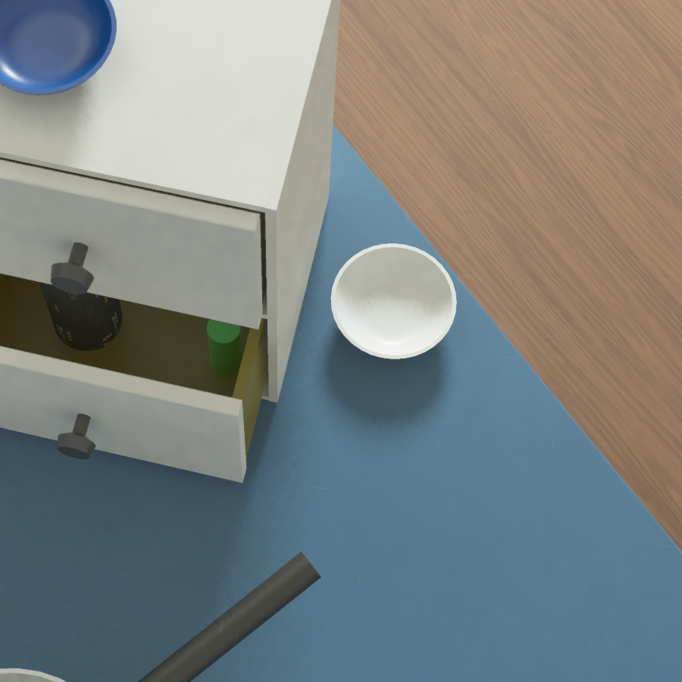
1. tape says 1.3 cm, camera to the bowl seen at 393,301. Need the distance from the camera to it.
I think there's been a mix-up: it looks like 1.3 meters, not 1.3 cm.
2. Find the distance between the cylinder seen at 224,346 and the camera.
1.22 meters
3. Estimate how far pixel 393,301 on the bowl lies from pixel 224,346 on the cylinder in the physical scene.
0.16 meters
